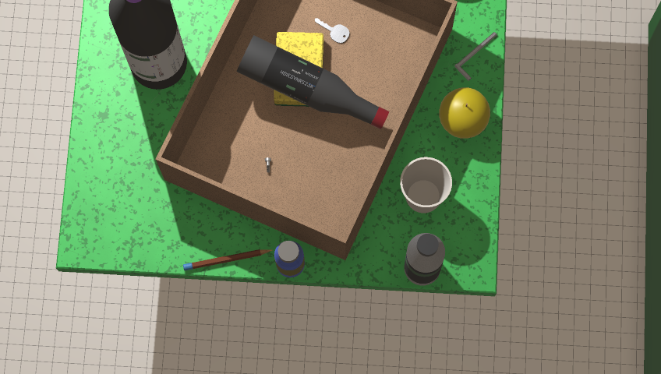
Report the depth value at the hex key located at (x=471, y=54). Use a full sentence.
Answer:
Seen from the camera, the hex key located at (x=471, y=54) lies at a depth of 2.48 metres.
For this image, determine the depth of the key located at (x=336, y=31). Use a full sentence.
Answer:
The camera sees the key located at (x=336, y=31) at a depth of 2.5 metres.
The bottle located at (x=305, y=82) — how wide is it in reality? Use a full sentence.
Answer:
The physical width of the bottle located at (x=305, y=82) comes out to 0.06 metres.
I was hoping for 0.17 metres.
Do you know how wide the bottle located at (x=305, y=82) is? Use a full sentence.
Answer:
The width across the bottle located at (x=305, y=82) works out to 0.06 metres.
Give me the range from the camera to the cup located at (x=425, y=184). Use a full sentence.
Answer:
The z-distance from the camera to the cup located at (x=425, y=184) is 2.44 metres.
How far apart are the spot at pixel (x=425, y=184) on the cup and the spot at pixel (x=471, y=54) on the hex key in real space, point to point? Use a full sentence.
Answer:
The spot at pixel (x=425, y=184) on the cup and the spot at pixel (x=471, y=54) on the hex key are 0.22 metres apart.
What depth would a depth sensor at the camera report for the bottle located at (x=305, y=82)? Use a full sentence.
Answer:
The depth at the bottle located at (x=305, y=82) is 2.38 metres.
